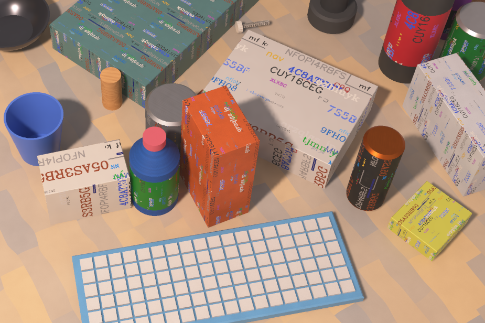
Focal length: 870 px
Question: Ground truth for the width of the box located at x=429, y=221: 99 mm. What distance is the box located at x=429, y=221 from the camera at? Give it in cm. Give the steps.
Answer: Physical size = 9.9 cm (given)
Edge pixels: (406, 202), (452, 237)
Apparent size = sqrt((452 - 406)**2 + (237 - 202)**2) = 58 px
Depth = focal length * physical size / apparent size = 870 * 9.9 / 58 = 148.5 cm
